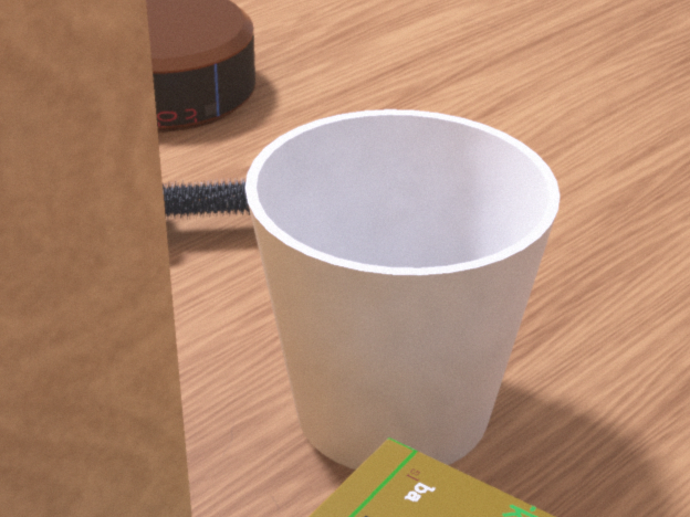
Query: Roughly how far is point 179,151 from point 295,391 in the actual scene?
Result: 19 centimetres
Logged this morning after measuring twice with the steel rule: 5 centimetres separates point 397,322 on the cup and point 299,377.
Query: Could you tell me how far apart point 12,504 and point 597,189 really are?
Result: 33 centimetres
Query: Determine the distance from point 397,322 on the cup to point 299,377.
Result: 5 centimetres
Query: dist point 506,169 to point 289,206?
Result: 7 centimetres
